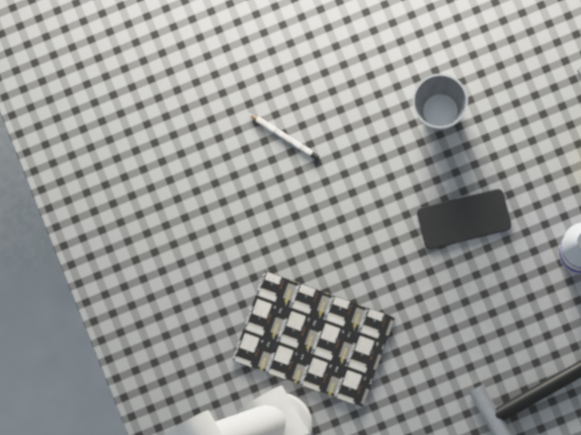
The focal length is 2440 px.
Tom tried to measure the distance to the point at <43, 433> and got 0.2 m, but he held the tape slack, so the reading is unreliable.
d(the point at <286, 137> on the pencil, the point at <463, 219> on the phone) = 0.32 m
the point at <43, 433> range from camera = 4.63 m
